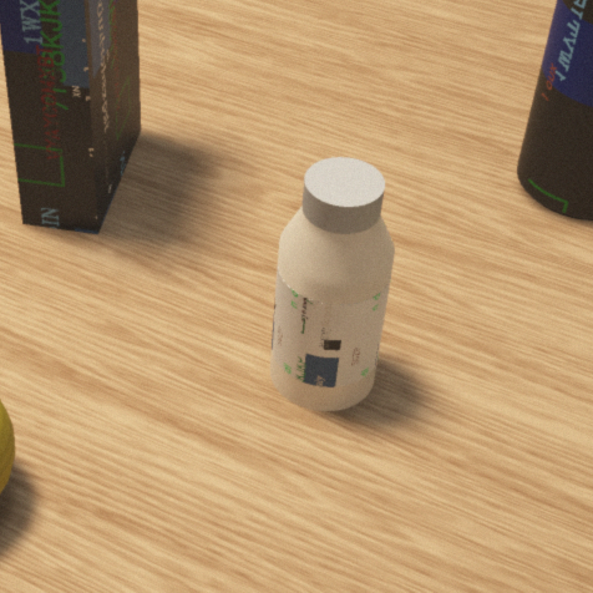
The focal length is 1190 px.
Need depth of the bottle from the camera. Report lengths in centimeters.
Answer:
The camera sees the bottle at a depth of 44.9 cm.
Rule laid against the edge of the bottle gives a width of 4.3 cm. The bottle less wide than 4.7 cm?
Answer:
Yes.
